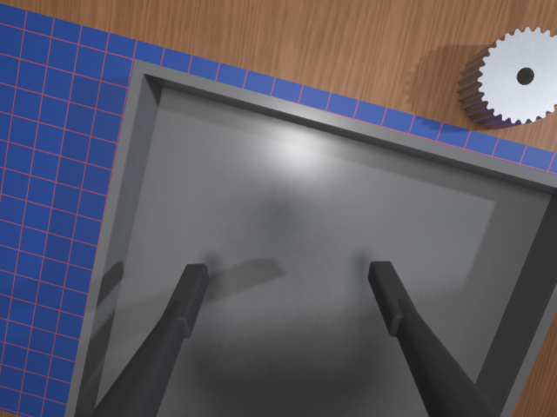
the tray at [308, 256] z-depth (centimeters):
16.4
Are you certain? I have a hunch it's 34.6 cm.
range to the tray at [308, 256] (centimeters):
16.4
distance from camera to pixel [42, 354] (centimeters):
18.2
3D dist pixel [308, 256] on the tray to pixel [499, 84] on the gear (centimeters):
13.2
